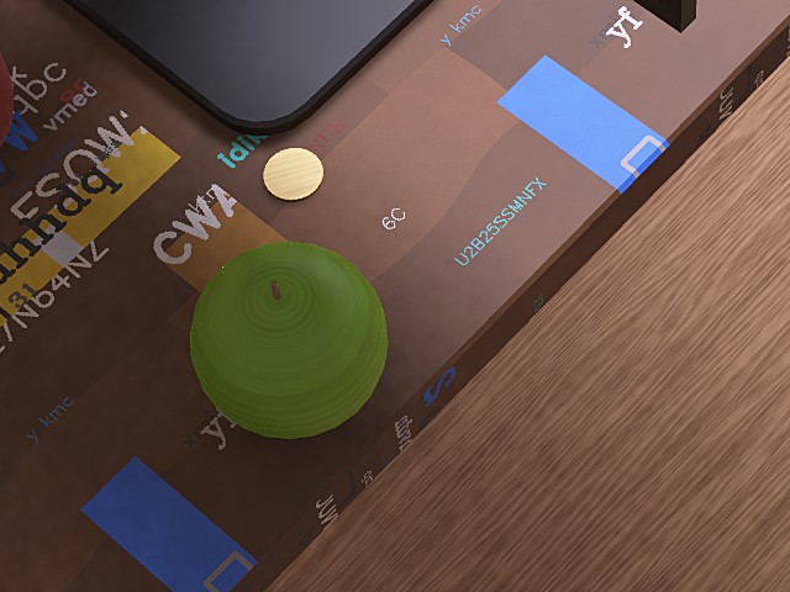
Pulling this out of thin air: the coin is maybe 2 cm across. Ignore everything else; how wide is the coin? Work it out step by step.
Distance from the camera ~ 101.0 cm
Endpoints: (263, 175), (322, 175)
Apparent span = 322 - 263 = 59 px
Focal length ~ 2520 px
Physical span = distance from the camera * apparent span / focal length = 101.0 * 59 / 2520 = 2.4 cm
